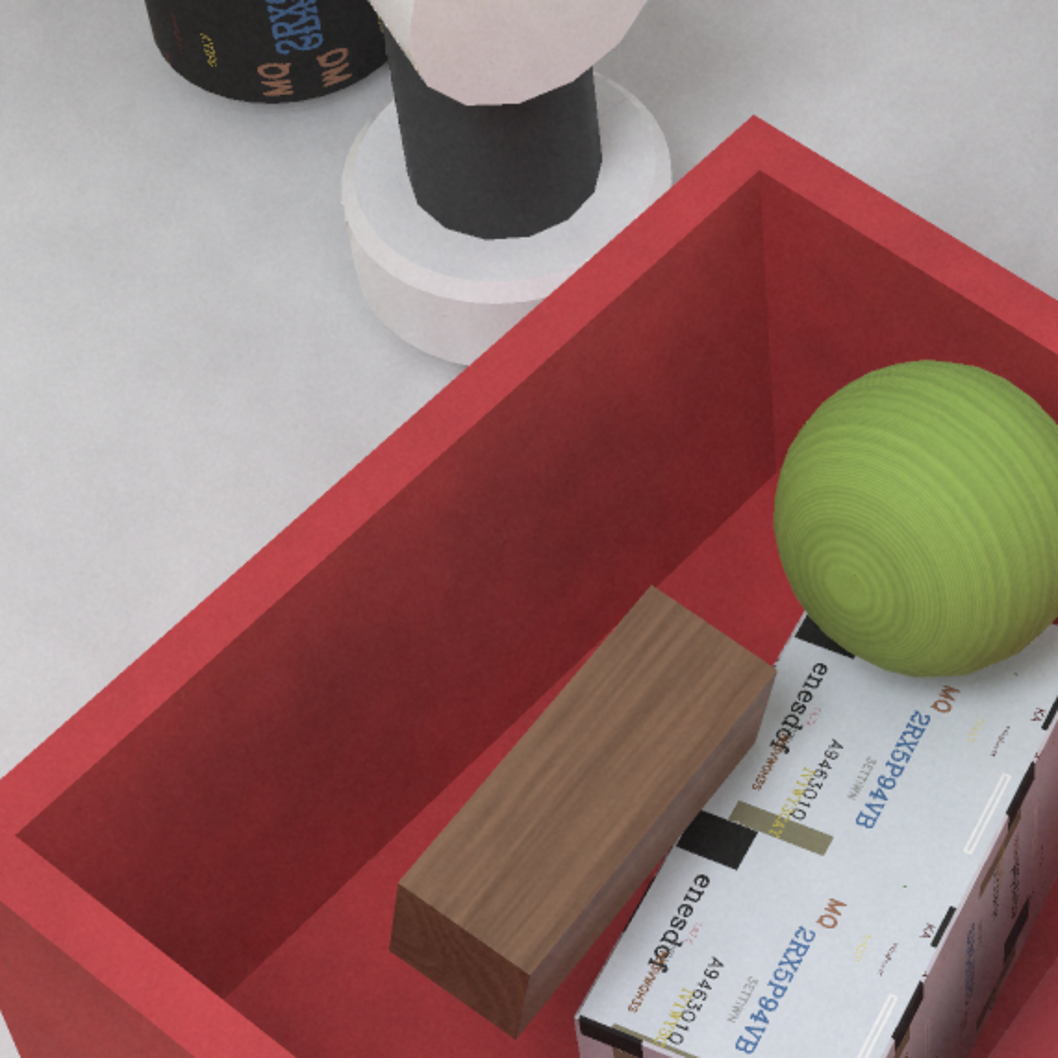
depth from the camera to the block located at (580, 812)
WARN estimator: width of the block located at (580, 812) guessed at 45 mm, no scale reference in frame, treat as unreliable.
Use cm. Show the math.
Real span ~ 4.1 cm
Edge pixels: (510, 752), (653, 867)
Span in pixels = sqrt((653 - 510)**2 + (867 - 752)**2) = 184 px
Focal length ~ 3630 px
Distance from the camera = focal length * real span / span in pixels = 3630 * 4.1 / 184 = 80.9 cm
